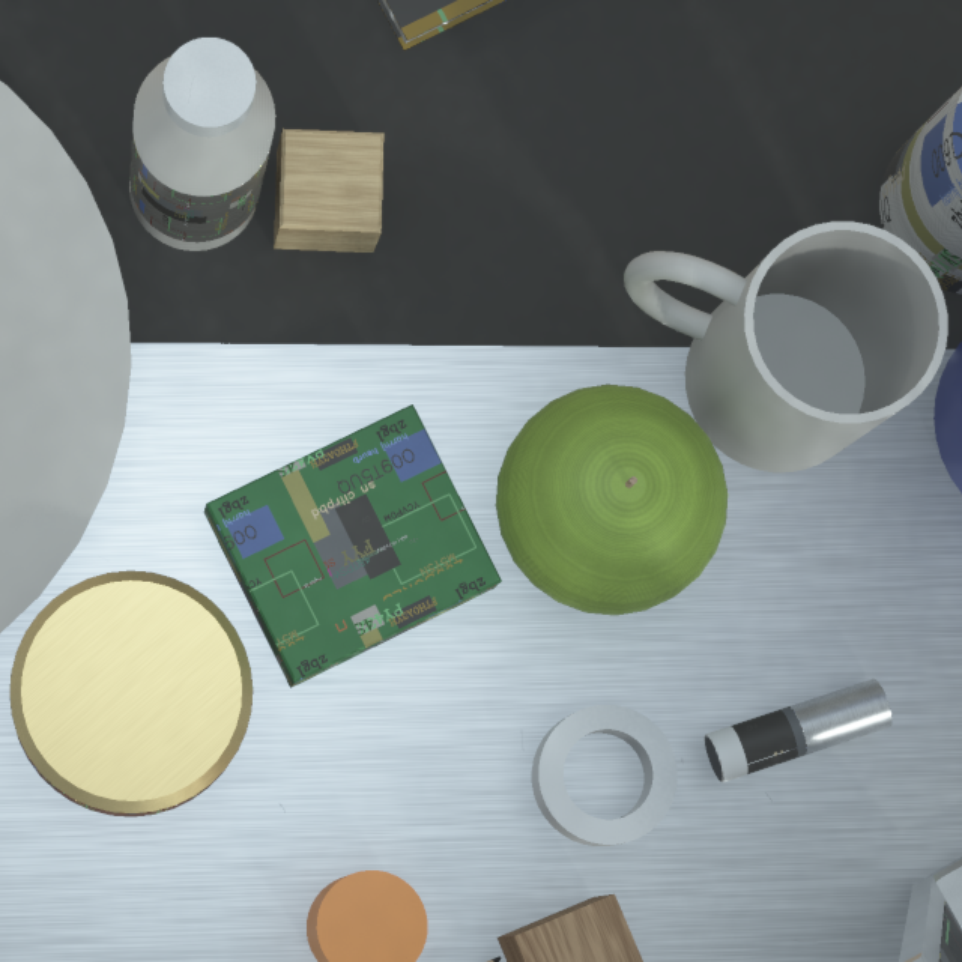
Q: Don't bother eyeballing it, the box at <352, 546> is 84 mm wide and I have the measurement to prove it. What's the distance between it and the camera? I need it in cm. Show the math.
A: Real span ≈ 8.4 cm (from the question)
Edge pixels: (245, 597), (457, 493)
Span in pixels = √((457 − 245)² + (597 − 493)²) = 236 px
Focal length ≈ 3350 px
Depth = focal length × real span ÷ span in pixels = 3350 × 8.4 ÷ 236 = 119.2 cm
